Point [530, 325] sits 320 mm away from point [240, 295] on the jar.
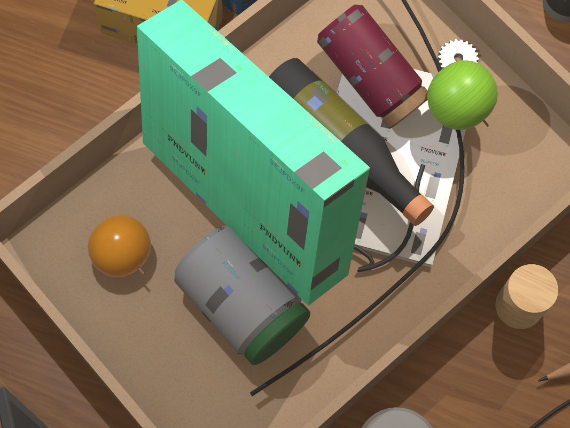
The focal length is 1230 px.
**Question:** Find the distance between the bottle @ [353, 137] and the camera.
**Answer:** 1318 mm

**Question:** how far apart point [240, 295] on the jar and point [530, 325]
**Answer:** 320 mm

